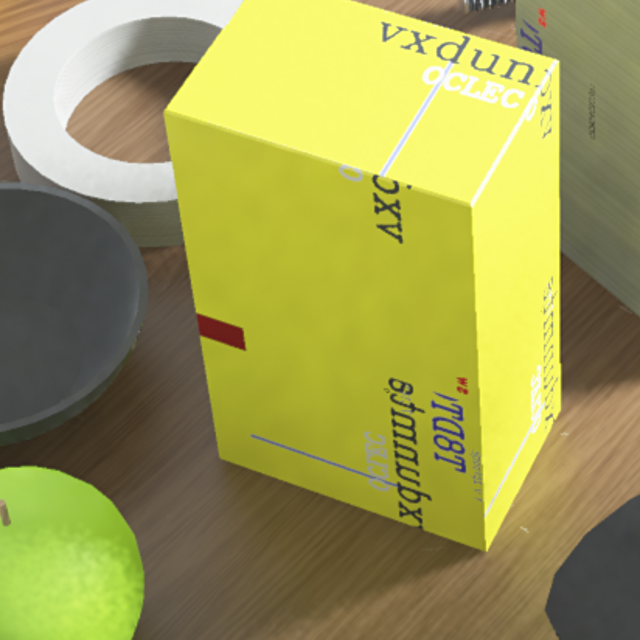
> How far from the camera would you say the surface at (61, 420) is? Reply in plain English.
In camera coordinates, the surface at (61, 420) has a depth of 864 mm.
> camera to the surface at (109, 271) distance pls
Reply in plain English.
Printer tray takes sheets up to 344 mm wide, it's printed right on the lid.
The camera sees the surface at (109, 271) at a depth of 913 mm.
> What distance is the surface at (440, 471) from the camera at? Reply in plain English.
The surface at (440, 471) sits 829 mm from the camera.
